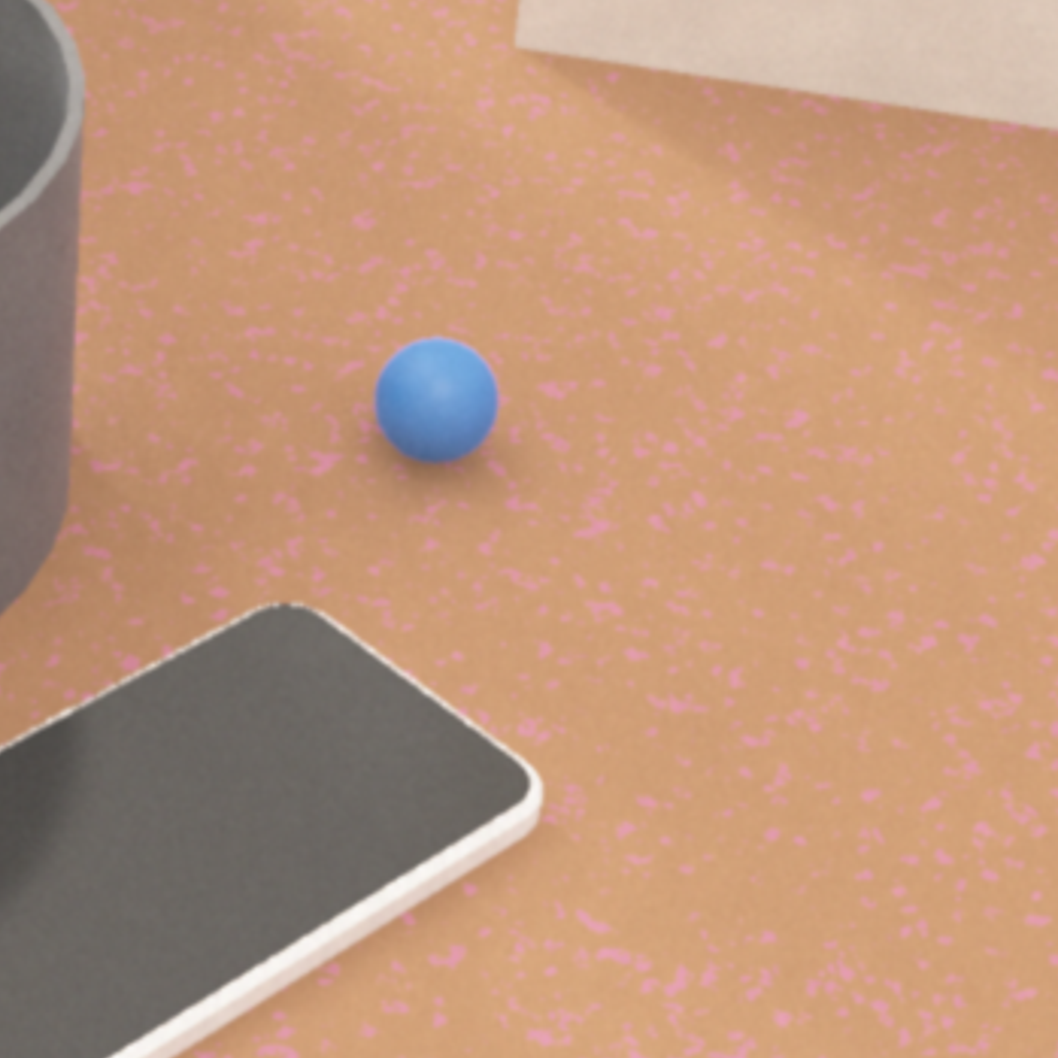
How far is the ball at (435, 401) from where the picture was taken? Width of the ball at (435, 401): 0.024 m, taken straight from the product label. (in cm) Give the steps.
Real span ~ 2.4 cm (given)
Edge pixels: (393, 444), (479, 359)
Apparent span = sqrt((479 - 393)**2 + (444 - 359)**2) = 121 px
Focal length ~ 3110 px
Depth = focal length * real span / apparent span = 3110 * 2.4 / 121 = 61.7 cm
